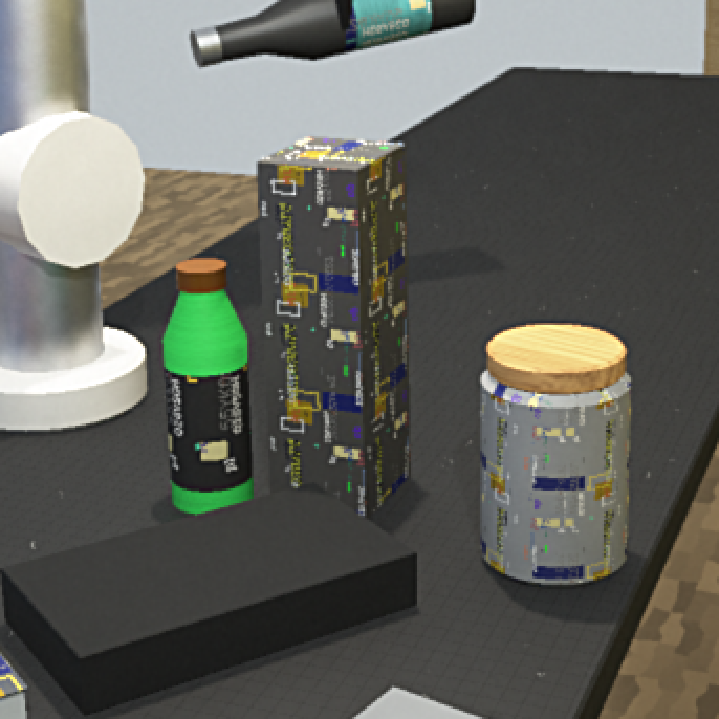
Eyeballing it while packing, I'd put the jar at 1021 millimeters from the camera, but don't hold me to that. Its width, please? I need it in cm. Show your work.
Depth ≈ 87.7 cm
Endpoints: (483, 456), (627, 456)
Span in the image = 627 − 483 = 144 px
Focal length ≈ 1610 px
True span = depth × span in the image ÷ focal length = 87.7 × 144 ÷ 1610 = 7.8 cm
